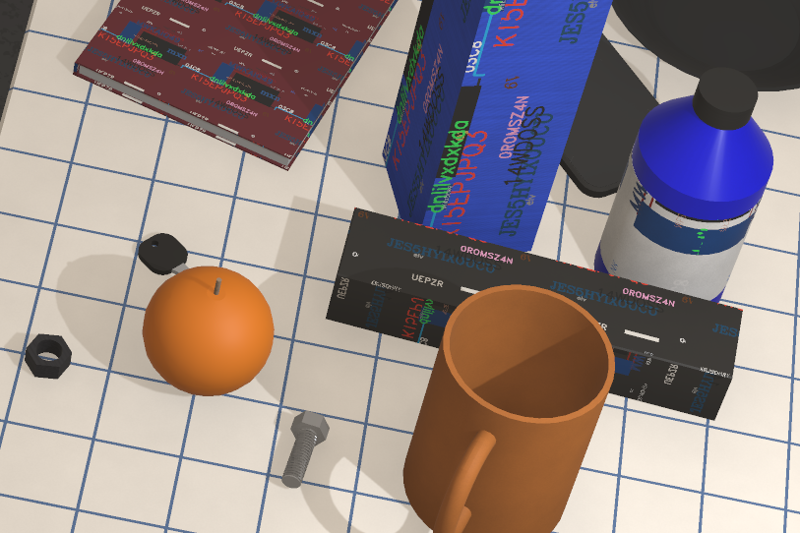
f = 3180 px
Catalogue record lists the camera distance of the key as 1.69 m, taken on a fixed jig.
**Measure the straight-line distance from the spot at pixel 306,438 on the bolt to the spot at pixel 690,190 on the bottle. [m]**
0.24 m.

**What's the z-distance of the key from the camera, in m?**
1.69 m.

